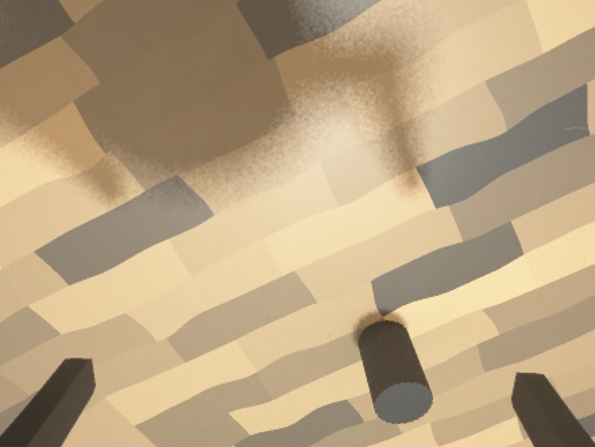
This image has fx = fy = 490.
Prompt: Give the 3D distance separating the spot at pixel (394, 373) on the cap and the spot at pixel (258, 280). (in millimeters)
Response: Measured in 3D, the distance from the spot at pixel (394, 373) on the cap to the spot at pixel (258, 280) is 57 mm.

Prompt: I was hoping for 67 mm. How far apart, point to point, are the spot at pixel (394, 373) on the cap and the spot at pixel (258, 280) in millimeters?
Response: The vector from the spot at pixel (394, 373) on the cap to the spot at pixel (258, 280) has a length of 57 mm.

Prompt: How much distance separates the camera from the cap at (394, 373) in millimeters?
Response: The cap at (394, 373) sits 169 mm from the camera.

